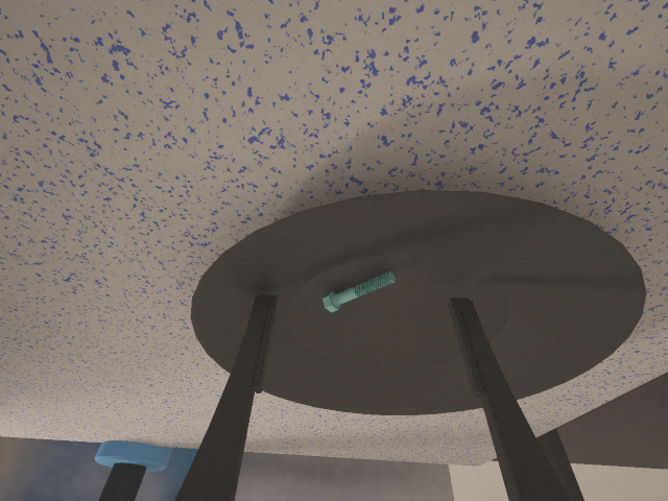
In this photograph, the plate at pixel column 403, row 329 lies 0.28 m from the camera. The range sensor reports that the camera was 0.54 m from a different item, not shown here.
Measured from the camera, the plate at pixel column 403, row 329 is 0.28 m away.
